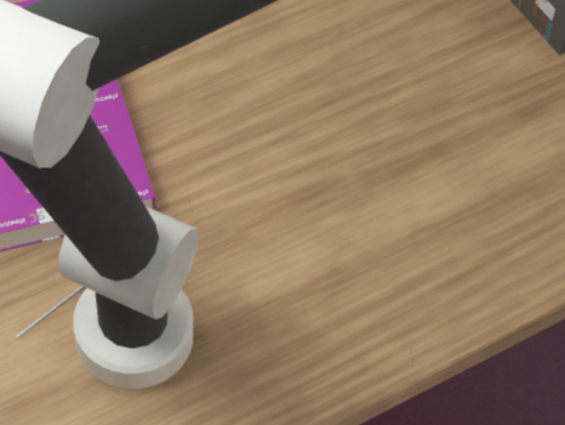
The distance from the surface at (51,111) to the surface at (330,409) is 531 mm.
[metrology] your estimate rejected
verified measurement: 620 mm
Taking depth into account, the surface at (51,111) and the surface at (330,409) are 620 mm apart.
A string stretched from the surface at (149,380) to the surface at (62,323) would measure 113 mm.
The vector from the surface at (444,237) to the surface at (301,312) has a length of 173 mm.
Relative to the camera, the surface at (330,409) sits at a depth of 1441 mm.
